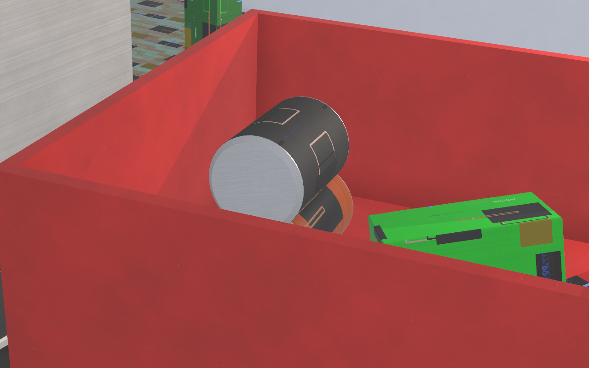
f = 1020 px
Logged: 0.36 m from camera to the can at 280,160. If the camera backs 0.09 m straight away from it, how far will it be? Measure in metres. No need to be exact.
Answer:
Going by the figure you gave, it's 0.45 m.
